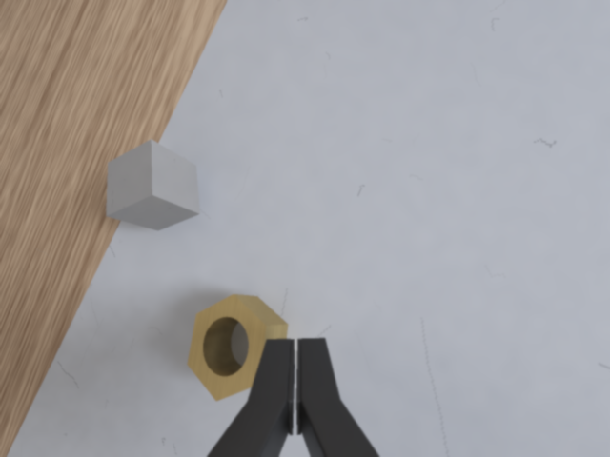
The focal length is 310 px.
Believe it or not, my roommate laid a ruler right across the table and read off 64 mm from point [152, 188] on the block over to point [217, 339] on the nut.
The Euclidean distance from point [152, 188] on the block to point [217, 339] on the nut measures 64 mm.
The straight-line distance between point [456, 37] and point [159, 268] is 157 mm.
